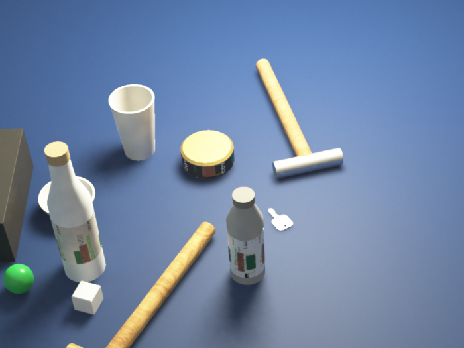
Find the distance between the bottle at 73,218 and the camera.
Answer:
Around 1.29 m
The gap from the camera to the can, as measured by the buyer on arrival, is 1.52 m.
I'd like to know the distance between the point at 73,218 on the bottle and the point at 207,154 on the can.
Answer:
Around 0.3 m
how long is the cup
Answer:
Around 0.12 m
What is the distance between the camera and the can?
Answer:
1.52 m
